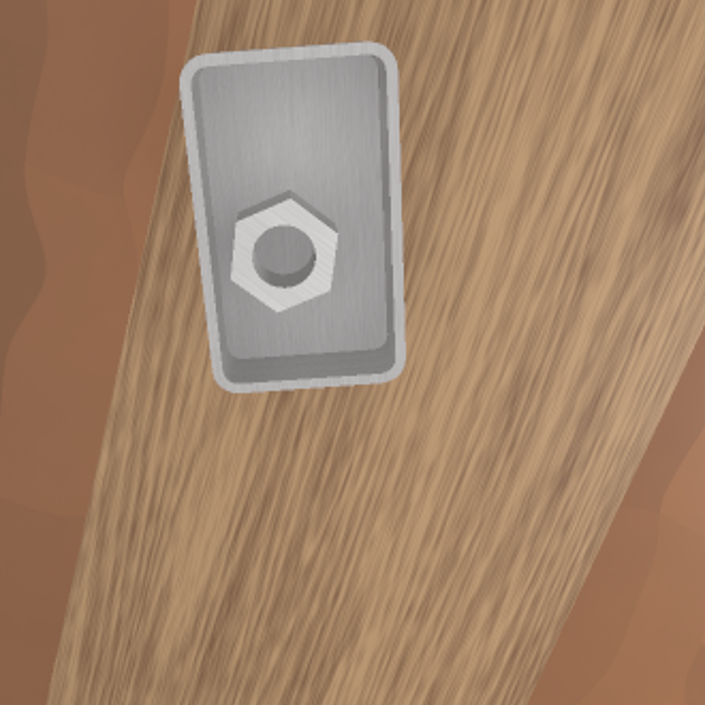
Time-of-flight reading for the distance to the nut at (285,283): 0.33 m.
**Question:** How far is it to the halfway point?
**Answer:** 0.165 m.

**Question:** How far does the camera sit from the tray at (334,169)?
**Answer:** Approx. 0.33 m.

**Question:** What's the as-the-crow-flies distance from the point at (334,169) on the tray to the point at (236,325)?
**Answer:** Approx. 0.075 m.

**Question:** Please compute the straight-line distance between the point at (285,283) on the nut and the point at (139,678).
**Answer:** Approx. 0.219 m.

